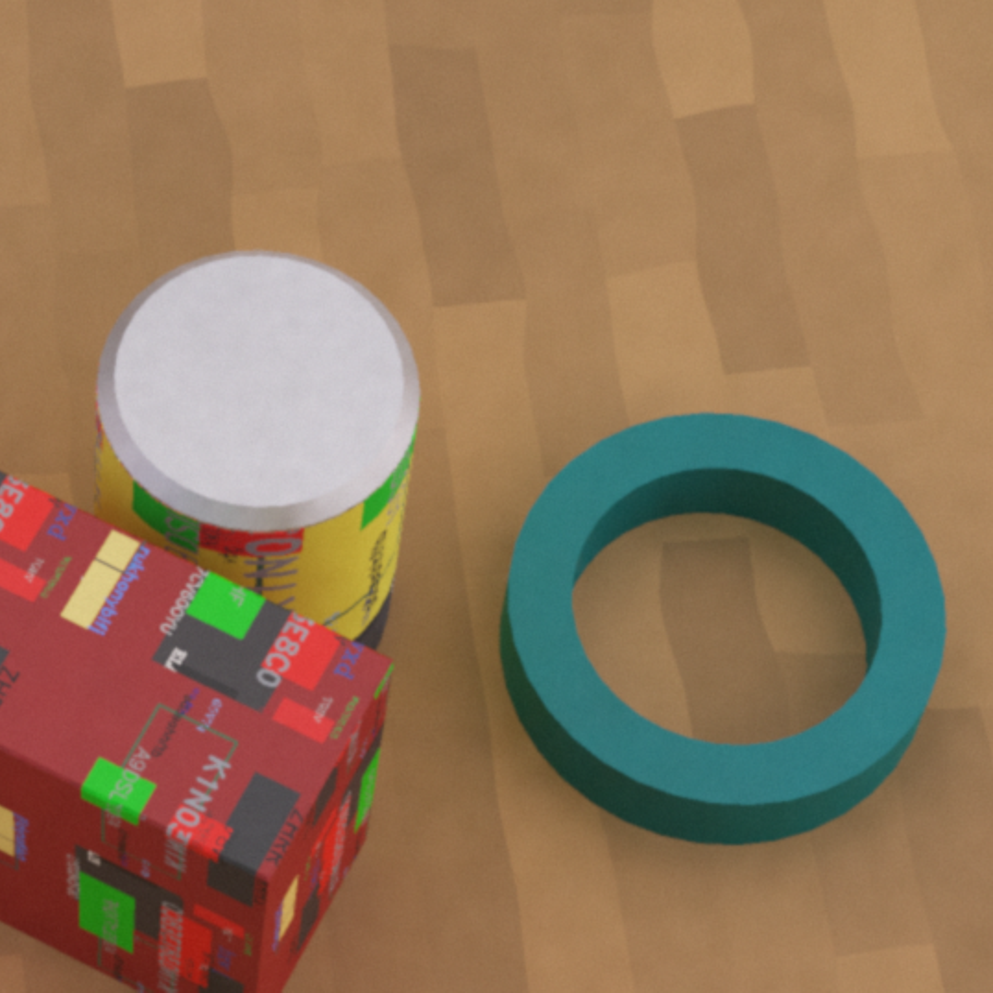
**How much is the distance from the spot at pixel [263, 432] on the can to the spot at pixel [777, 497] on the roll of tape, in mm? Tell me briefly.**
roughly 167 millimeters

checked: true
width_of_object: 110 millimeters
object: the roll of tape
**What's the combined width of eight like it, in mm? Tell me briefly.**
That comes to 880 millimeters.

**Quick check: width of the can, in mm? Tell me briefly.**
74 millimeters

